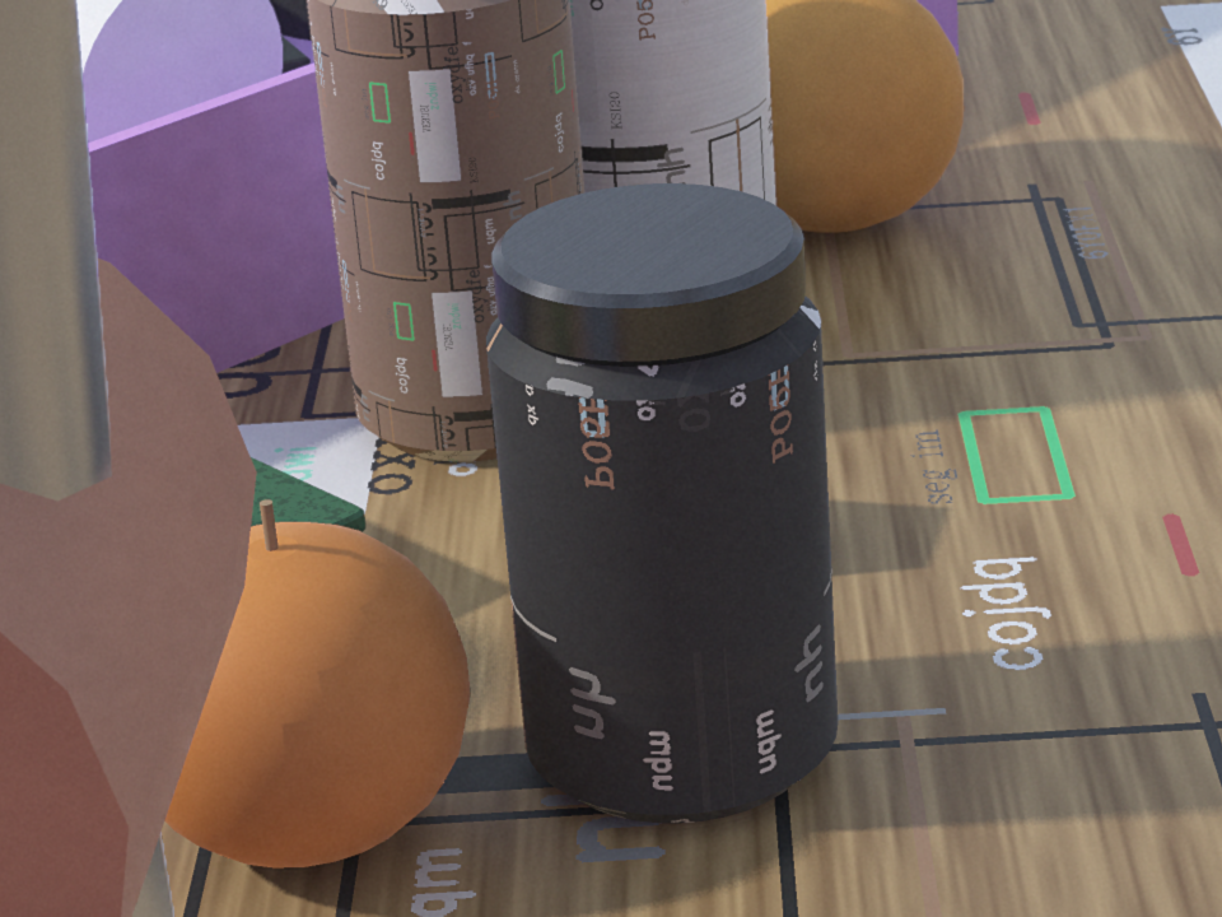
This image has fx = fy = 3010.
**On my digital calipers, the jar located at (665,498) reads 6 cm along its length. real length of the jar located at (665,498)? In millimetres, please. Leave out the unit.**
60

